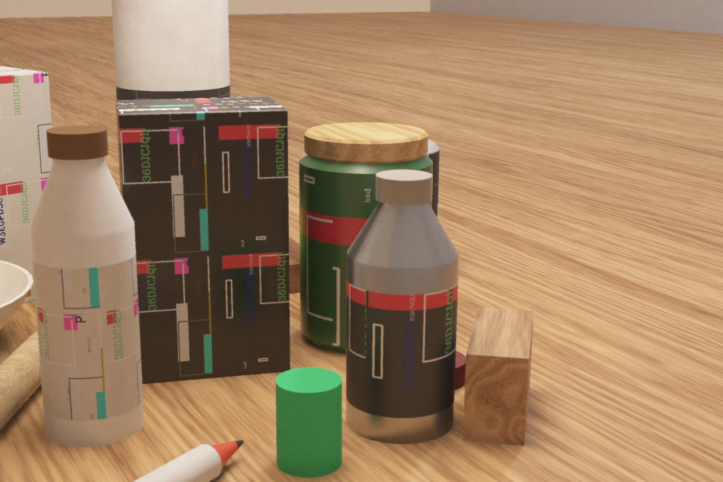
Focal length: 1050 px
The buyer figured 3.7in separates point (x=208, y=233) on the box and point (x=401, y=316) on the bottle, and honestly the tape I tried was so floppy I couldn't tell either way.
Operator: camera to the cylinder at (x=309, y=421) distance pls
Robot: The camera is 20.2in from the cylinder at (x=309, y=421).
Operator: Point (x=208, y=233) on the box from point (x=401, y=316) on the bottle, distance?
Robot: About 5.7in, straight-line.
